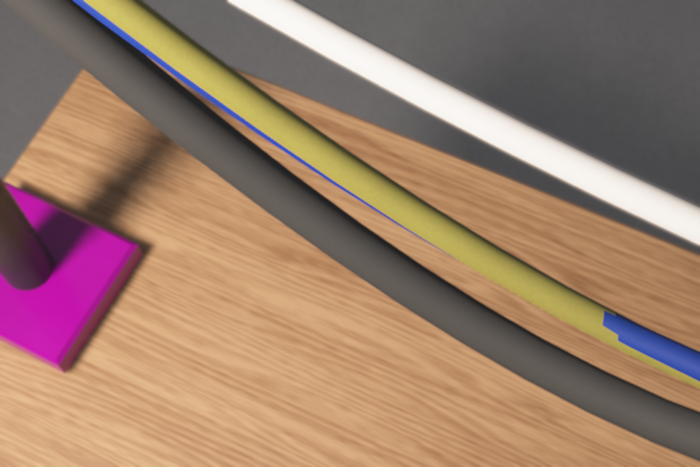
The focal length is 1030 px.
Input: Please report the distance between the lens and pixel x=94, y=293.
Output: 46 cm
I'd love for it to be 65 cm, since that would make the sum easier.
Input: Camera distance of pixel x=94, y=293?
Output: 46 cm
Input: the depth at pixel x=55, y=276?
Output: 46.4 cm
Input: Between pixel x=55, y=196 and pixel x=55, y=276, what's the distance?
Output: 5.2 cm
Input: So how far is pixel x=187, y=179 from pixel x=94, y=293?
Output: 7.6 cm
